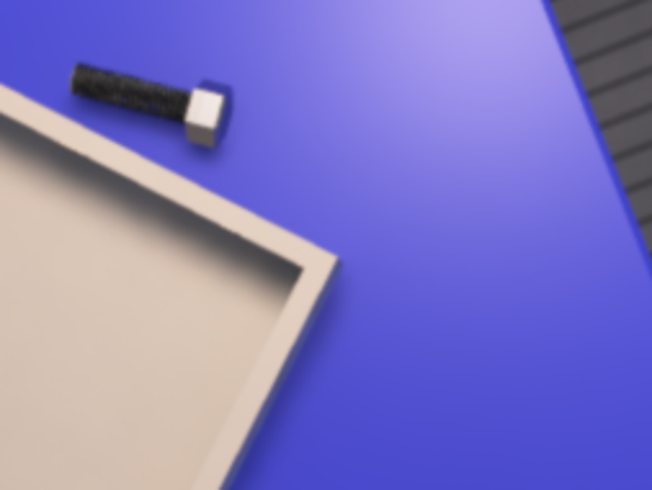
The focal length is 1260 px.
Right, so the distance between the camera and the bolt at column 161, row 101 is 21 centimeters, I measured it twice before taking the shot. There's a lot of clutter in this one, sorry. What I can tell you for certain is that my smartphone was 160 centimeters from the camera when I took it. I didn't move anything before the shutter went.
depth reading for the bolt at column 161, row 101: 21 centimeters.
